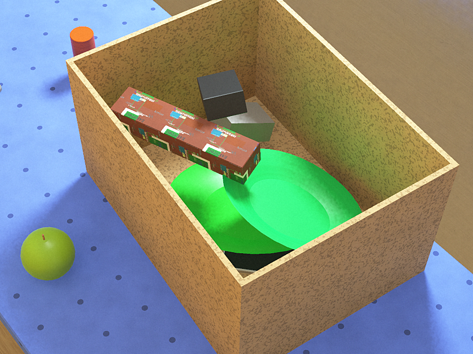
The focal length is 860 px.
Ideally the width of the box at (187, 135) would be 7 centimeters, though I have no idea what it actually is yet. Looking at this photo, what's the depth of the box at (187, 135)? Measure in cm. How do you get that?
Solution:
Actual size ~ 5.5 cm
Opposite edges: (176, 154), (194, 114)
Apparent size = sqrt((194 - 176)**2 + (154 - 114)**2) = 44 px
Depth = focal length * actual size / apparent size = 860 * 5.5 / 44 = 107.5 cm
